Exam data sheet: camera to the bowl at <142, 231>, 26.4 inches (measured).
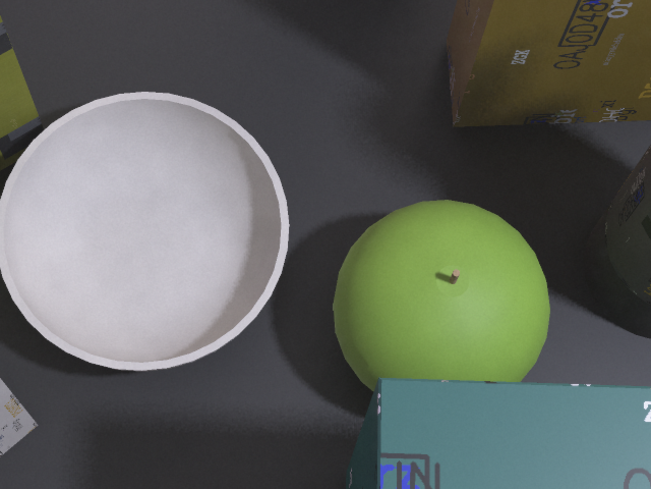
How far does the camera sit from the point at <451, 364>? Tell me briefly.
That's 23.1 inches.
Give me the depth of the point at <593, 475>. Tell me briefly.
The depth is 17.8 inches.
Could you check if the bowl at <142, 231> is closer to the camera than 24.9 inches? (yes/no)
No.
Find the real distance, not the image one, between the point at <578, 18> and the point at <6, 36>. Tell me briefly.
It comes to 8.8 inches.
